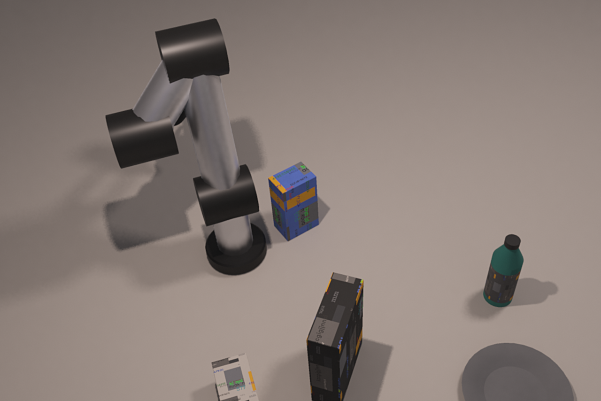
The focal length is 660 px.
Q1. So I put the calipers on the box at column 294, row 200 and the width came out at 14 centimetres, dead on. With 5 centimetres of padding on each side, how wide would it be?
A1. Going by the figure you gave, it's 24 centimetres.

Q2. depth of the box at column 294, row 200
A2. The distance between the lens and the box at column 294, row 200 is 197 centimetres.

